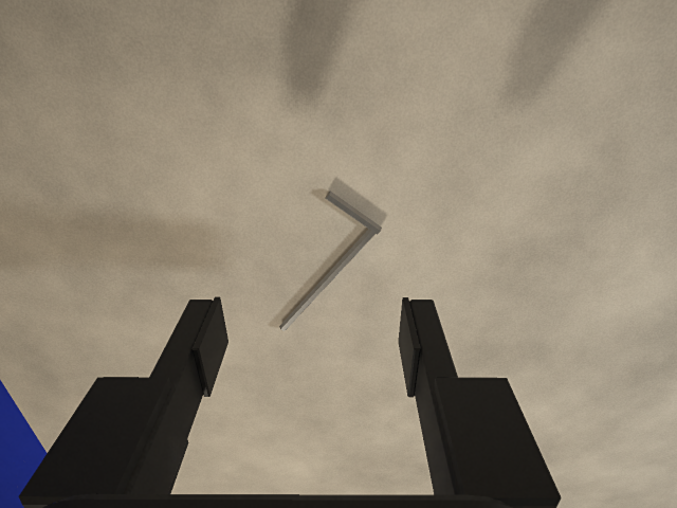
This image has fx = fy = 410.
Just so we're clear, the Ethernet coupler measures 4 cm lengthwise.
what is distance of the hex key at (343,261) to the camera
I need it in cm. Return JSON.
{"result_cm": 18}
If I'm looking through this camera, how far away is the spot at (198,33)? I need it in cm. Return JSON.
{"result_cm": 14}
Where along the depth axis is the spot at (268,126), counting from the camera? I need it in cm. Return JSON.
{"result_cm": 15}
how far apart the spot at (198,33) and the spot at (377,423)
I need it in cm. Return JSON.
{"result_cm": 22}
